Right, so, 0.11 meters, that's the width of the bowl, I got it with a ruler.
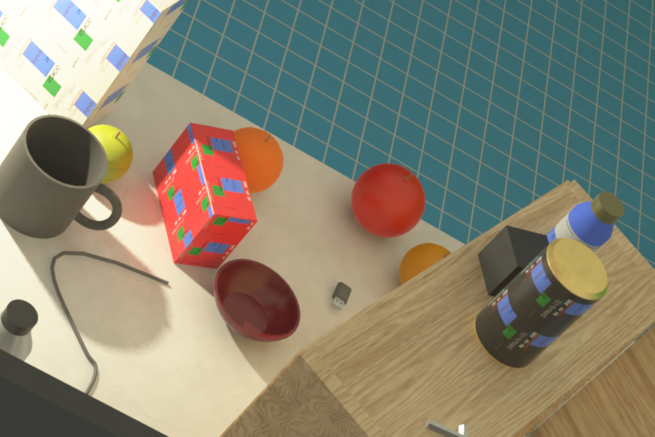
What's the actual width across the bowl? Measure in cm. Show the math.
Actual size ≈ 11.0 cm (given)
There's nothing to calculate: the width is 11.0 cm.
